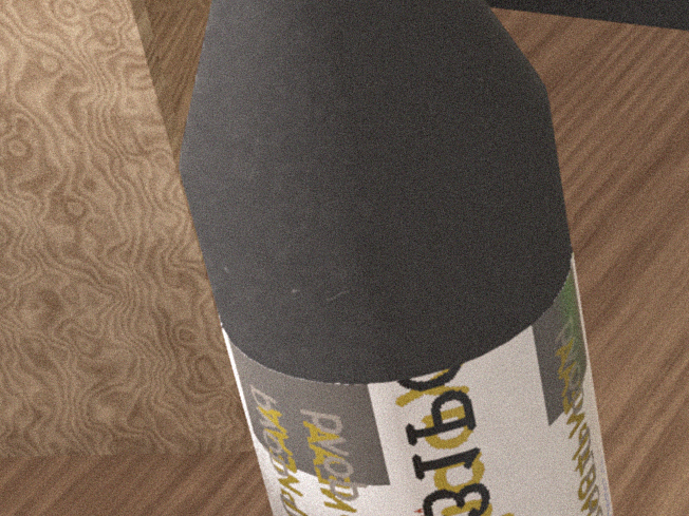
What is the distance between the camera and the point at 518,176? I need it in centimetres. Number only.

39.2

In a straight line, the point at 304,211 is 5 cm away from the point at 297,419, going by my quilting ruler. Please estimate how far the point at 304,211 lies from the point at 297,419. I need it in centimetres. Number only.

5

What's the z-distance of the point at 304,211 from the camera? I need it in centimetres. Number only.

36.1

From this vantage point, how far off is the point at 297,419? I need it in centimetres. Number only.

39.2

